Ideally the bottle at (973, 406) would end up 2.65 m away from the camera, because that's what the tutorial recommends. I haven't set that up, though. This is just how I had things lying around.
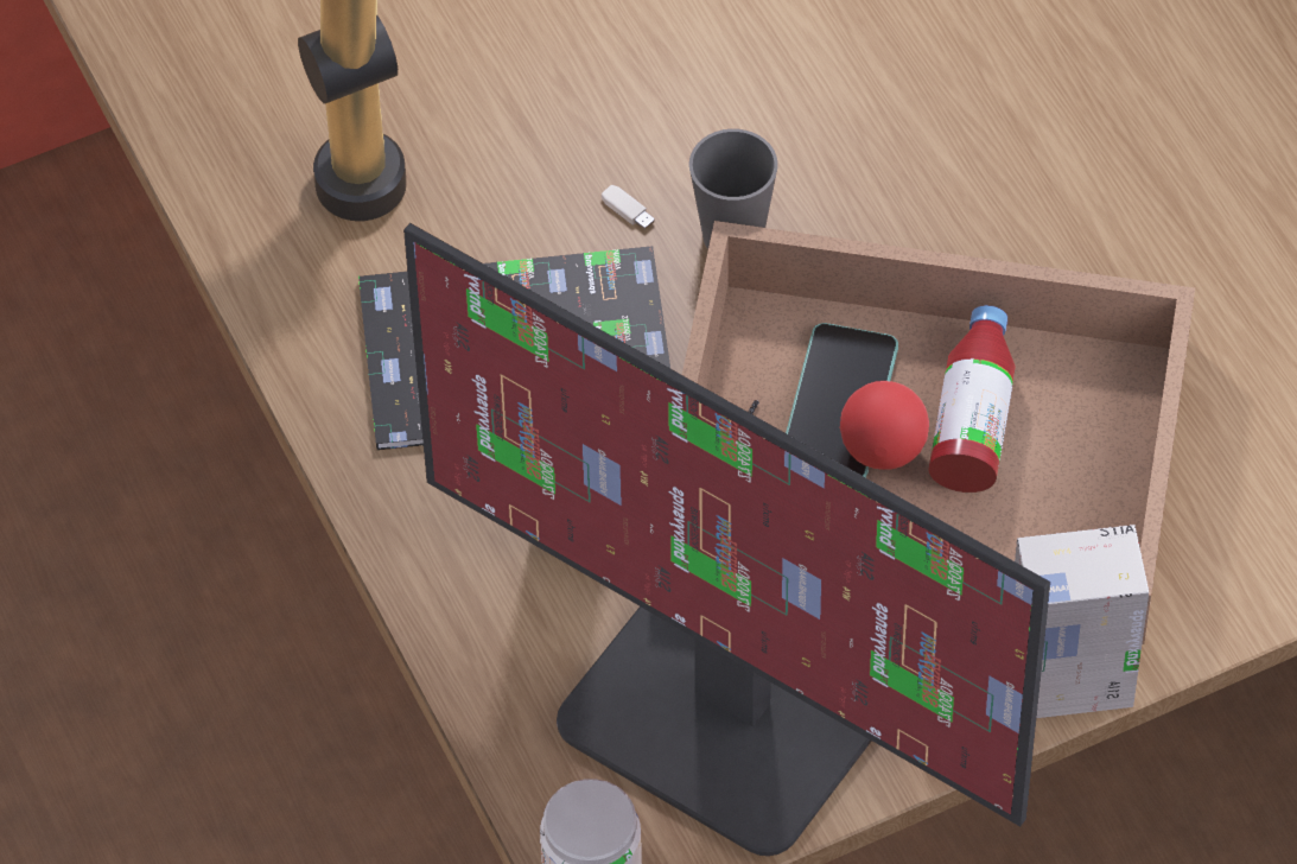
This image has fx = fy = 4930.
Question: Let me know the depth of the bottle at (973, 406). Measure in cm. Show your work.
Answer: Physical size ≈ 5.4 cm
Edge pixels: (942, 393), (1008, 404)
Size in the image = √((1008 - 942)² + (404 - 393)²) = 67 px
Depth = focal length · physical size / size in the image = 4930 · 5.4 / 67 = 397.3 cm
